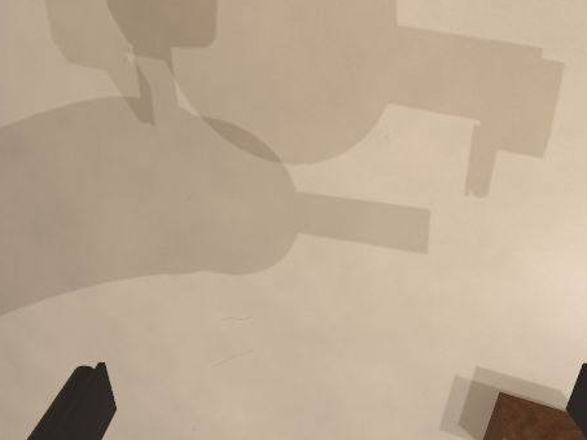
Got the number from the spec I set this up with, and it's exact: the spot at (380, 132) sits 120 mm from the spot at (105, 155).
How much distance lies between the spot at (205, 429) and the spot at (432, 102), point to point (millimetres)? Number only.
186

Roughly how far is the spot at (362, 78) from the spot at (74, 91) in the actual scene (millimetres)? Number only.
124

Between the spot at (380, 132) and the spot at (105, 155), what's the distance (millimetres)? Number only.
120

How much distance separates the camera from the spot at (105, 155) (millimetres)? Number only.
192

